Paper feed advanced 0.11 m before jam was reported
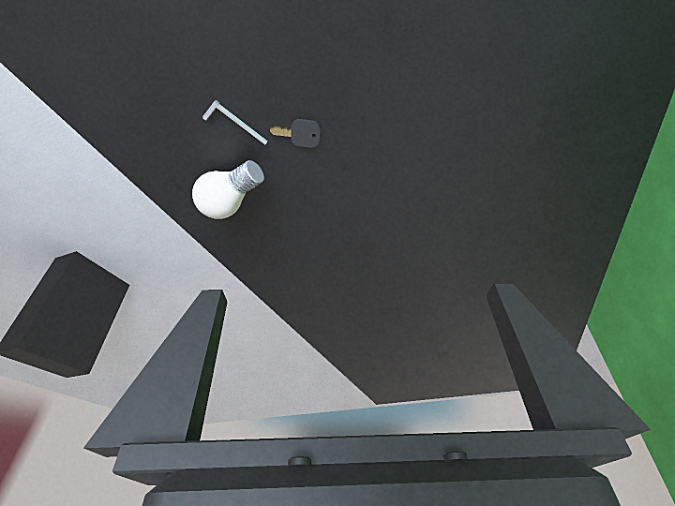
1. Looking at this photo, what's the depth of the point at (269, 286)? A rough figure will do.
about 0.56 m
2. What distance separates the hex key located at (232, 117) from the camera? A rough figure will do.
about 0.32 m
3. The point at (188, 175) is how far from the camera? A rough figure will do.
about 0.38 m
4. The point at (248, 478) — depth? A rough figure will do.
about 0.07 m
